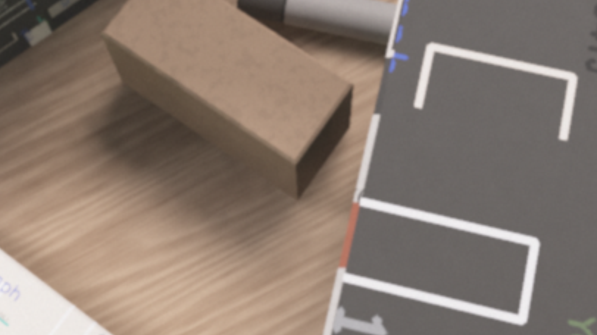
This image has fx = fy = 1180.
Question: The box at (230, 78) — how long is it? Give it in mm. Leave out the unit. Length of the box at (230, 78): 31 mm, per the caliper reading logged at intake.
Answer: 31

